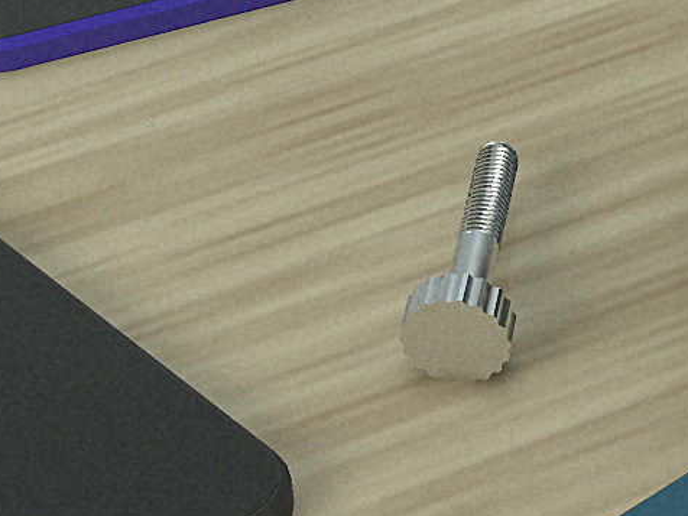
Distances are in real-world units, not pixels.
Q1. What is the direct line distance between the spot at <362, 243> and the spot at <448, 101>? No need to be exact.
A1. 2 inches

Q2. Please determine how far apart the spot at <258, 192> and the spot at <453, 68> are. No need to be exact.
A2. 2 inches

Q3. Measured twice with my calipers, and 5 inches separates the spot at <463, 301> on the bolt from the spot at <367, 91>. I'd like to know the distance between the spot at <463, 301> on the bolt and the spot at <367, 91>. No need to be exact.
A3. 5 inches

